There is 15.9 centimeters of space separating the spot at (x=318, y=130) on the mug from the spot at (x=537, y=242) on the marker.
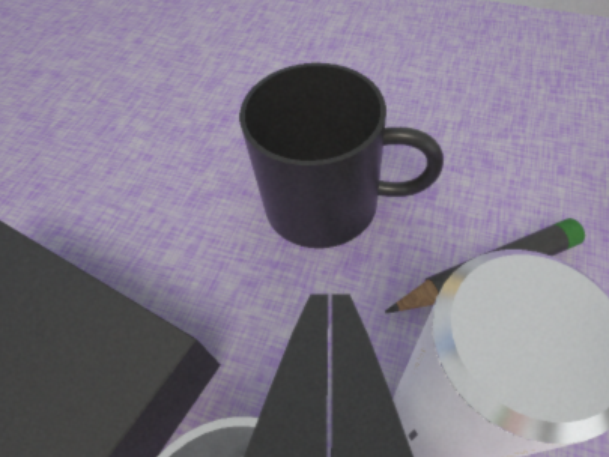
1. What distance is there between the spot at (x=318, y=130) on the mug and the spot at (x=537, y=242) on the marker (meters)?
0.159 metres.
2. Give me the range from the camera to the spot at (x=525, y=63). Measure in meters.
0.364 metres.
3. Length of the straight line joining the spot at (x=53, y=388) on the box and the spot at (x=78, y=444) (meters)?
0.03 metres.
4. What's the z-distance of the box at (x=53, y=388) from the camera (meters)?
0.198 metres.
